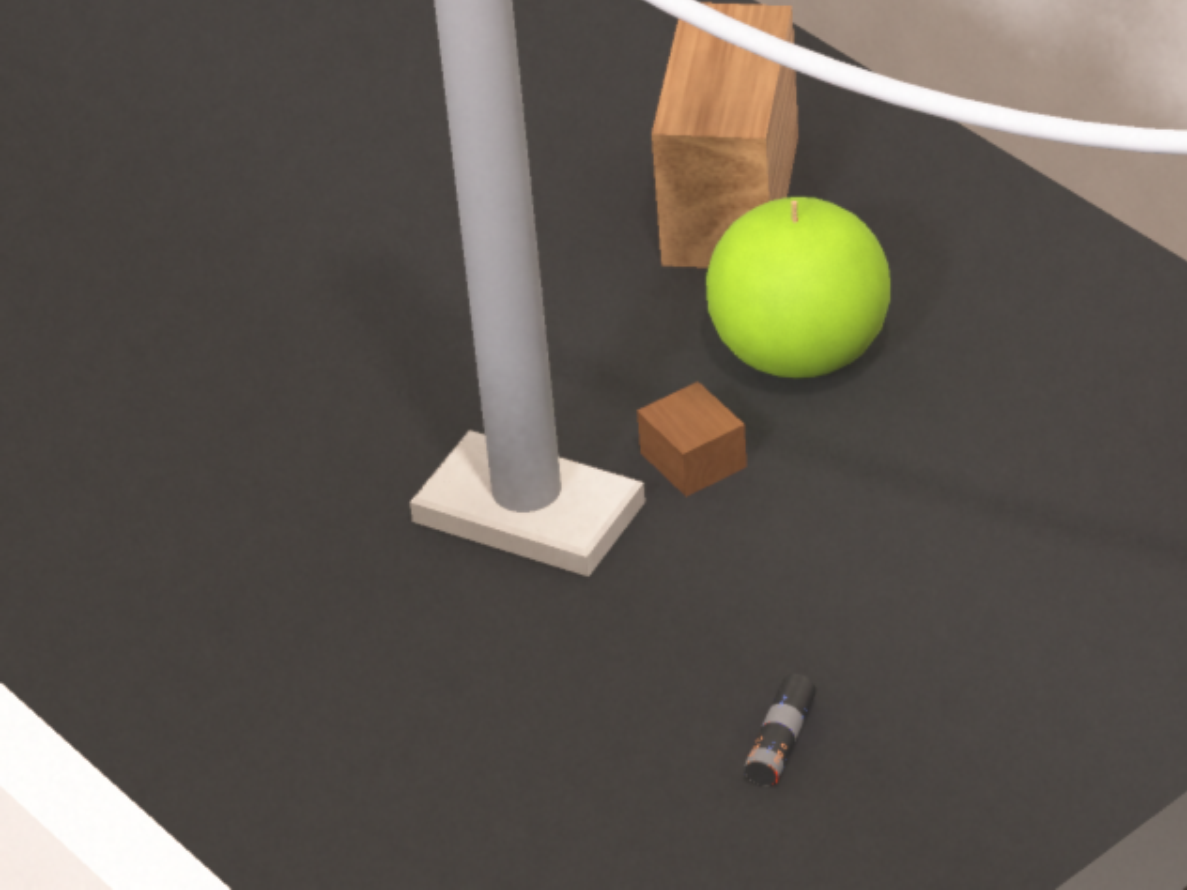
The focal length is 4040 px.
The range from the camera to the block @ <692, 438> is 1.7 m.
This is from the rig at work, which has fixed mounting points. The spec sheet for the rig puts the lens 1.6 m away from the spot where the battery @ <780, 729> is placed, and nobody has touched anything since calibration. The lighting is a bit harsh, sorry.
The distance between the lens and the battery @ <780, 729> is 1.6 m.
